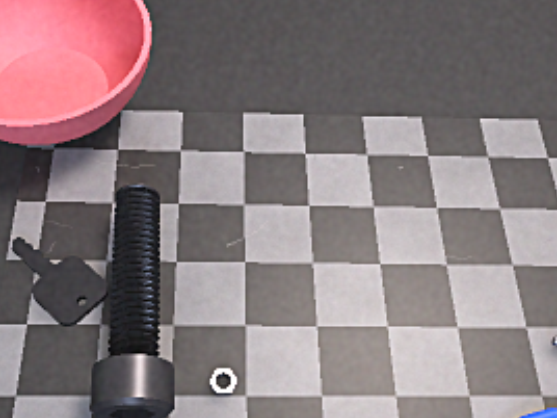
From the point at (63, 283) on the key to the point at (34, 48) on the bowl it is 13.7cm.
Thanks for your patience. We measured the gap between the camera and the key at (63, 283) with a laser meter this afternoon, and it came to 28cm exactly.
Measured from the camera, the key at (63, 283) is 28cm away.
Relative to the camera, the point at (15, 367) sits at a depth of 26.2cm.
